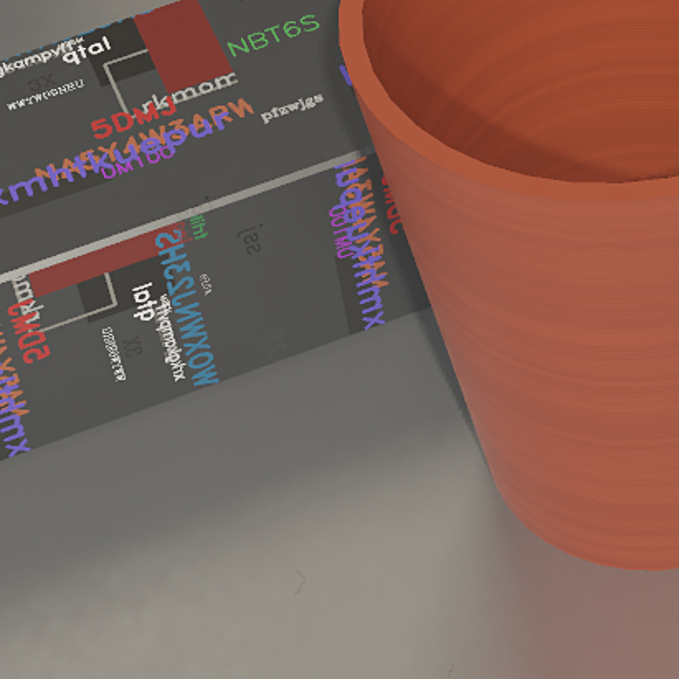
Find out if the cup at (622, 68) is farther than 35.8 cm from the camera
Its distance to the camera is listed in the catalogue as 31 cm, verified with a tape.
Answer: No
